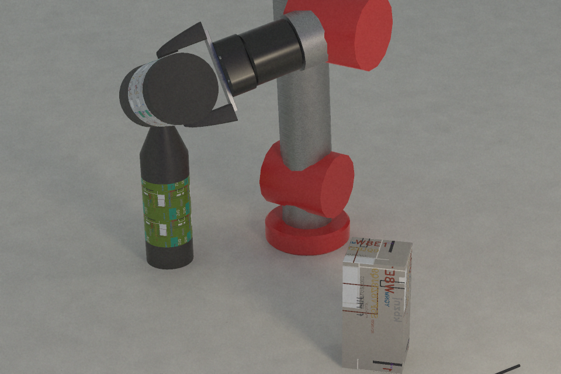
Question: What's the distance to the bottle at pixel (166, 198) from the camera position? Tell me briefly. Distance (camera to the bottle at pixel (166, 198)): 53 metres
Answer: It looks closer to 2.04 metres, so I'd double-check that 53 metres.

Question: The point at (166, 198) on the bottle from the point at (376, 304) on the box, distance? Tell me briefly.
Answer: Looks like 0.43 metres.

